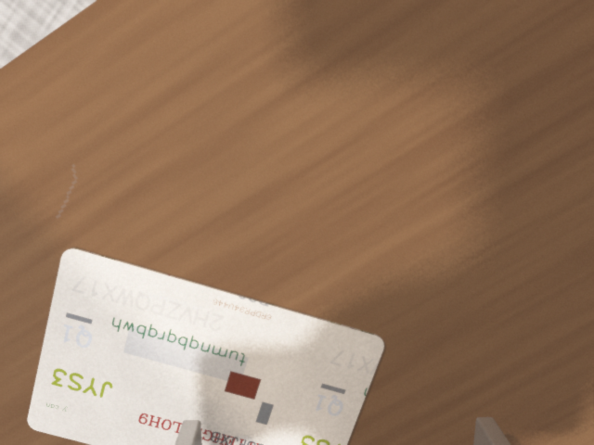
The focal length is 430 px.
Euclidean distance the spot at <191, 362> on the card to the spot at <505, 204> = 9 cm
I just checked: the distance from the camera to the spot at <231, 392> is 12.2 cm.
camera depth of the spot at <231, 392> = 12.2 cm
